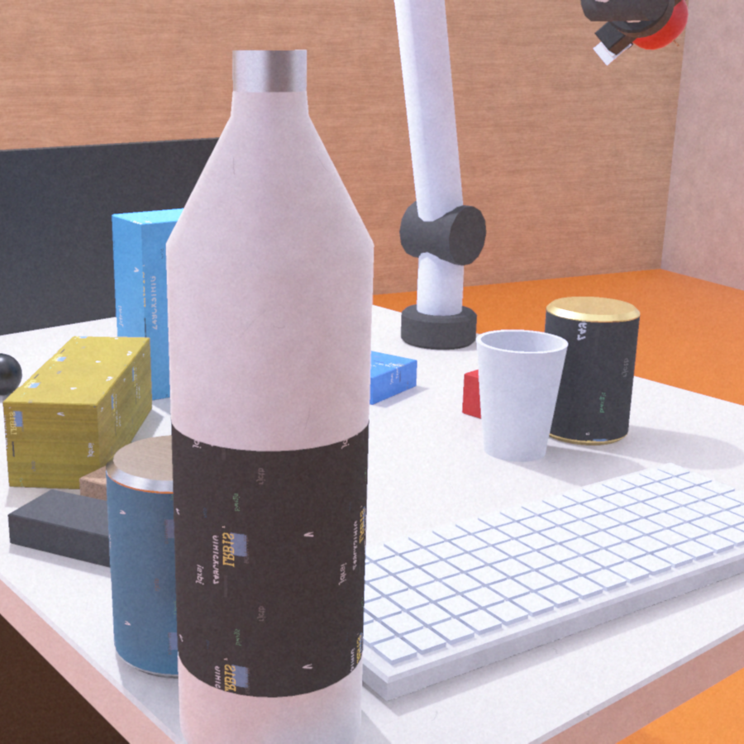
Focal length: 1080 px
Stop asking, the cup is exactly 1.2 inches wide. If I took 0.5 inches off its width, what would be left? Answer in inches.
0.7 inches
